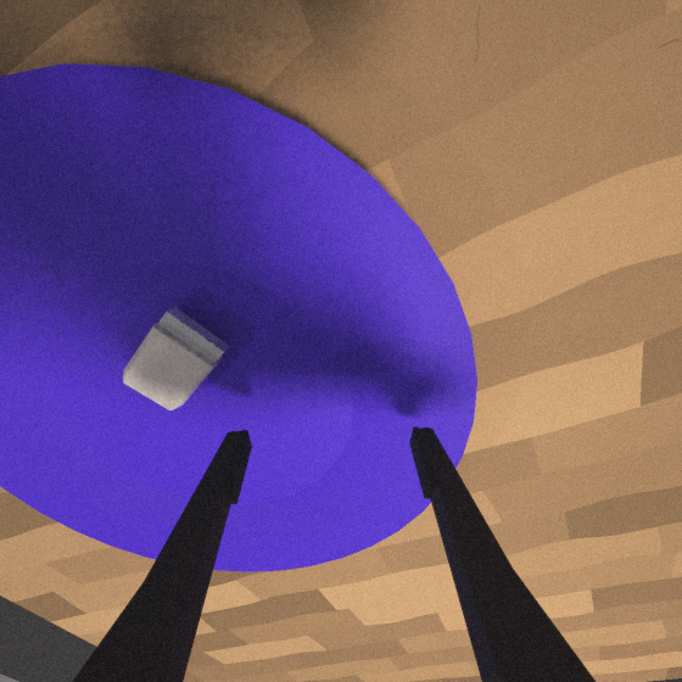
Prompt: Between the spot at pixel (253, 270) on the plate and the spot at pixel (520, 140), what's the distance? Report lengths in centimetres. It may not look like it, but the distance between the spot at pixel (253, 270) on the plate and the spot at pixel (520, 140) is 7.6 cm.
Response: 7.6 cm.

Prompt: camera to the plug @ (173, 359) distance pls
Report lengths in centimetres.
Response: 8.9 cm.

